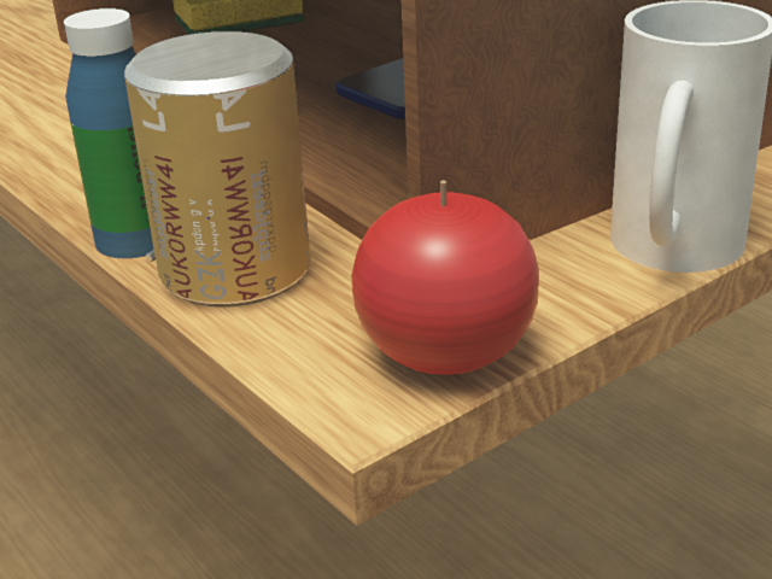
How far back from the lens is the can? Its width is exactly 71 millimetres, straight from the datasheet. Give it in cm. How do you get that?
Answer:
True span = 7.1 cm (from the question)
Opposite edges: (142, 179), (300, 159)
Apparent span = sqrt((300 - 142)^2 + (179 - 159)^2) = 159 px
Focal length ≈ 1120 px
Distance = focal length * true span / apparent span = 1120 * 7.1 / 159 = 50.0 cm
